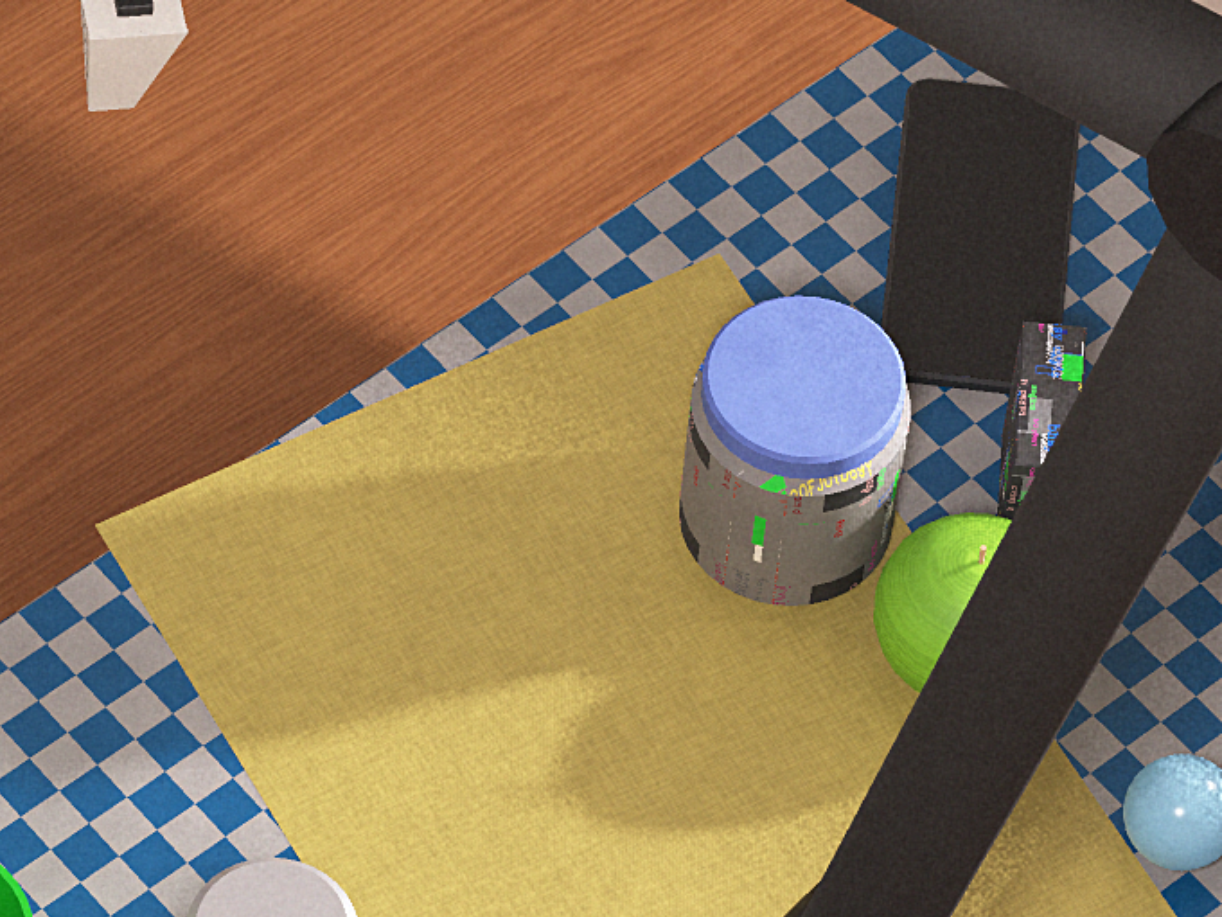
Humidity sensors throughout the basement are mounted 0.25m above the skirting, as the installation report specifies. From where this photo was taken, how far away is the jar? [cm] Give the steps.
True span: about 8.8 cm
Edge pixels: (687, 433), (901, 467)
Span in pixels = sqrt((901 - 687)^2 + (467 - 433)^2) = 217 px
Focal length: about 6630 px
Depth = focal length * true span / span in pixels = 6630 * 8.8 / 217 = 268.9 cm
